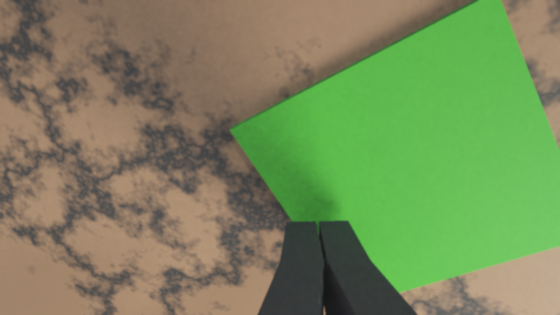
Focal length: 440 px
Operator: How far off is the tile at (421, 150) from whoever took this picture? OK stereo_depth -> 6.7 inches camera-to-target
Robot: 6.7 inches
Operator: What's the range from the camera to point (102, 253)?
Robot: Roughly 9.2 inches
